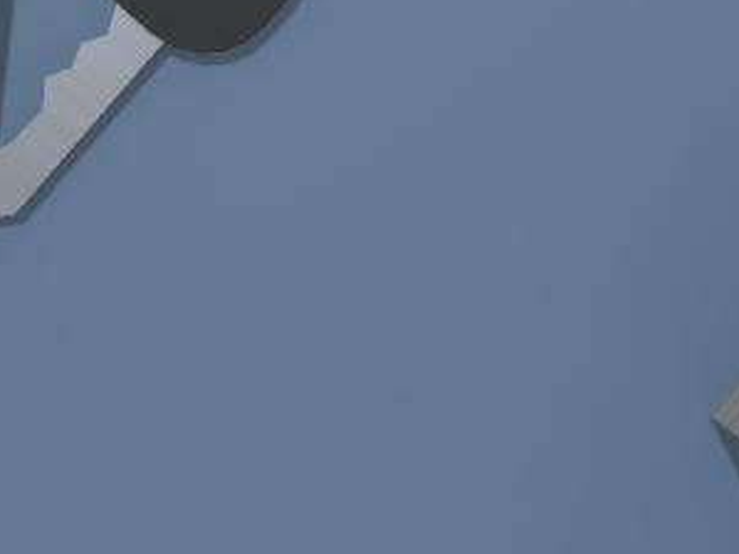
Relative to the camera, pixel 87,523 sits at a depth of 0.19 meters.
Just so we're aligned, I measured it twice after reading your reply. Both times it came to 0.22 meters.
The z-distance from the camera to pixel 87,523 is 0.22 meters.
